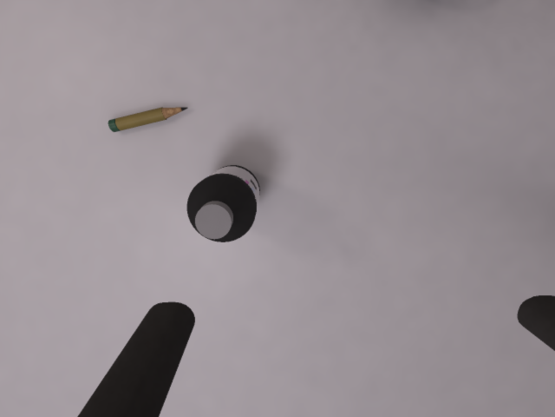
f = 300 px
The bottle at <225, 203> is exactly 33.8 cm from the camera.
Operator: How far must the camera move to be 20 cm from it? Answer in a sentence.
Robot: It works out to 13.8 cm.
